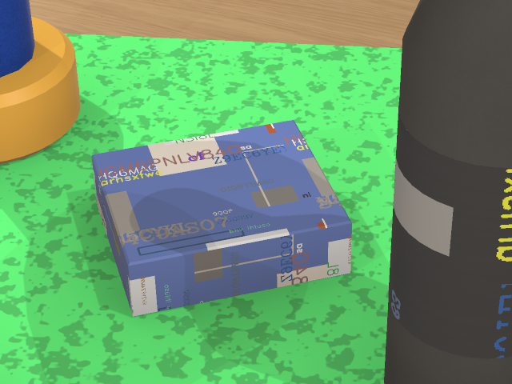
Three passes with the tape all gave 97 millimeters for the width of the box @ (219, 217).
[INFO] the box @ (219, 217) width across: 97 millimeters
